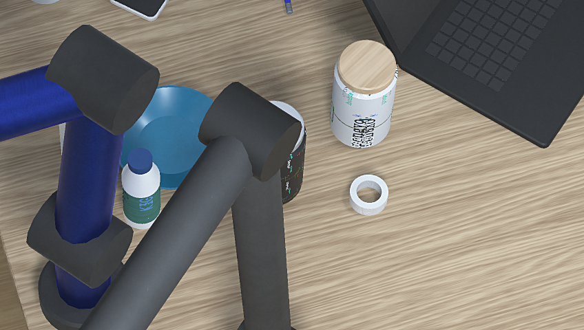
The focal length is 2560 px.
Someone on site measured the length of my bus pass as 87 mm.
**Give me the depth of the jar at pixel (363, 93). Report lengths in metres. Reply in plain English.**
The z-distance from the camera to the jar at pixel (363, 93) is 3.14 m.

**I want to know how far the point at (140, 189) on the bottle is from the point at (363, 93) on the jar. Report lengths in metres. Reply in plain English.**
A string stretched from the point at (140, 189) on the bottle to the point at (363, 93) on the jar would measure 0.3 m.

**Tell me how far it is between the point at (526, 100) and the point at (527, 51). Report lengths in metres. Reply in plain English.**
The 3D distance between the point at (526, 100) and the point at (527, 51) comes to 0.07 m.

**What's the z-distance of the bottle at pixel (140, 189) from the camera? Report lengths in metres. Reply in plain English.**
The range from the camera to the bottle at pixel (140, 189) is 3.1 m.

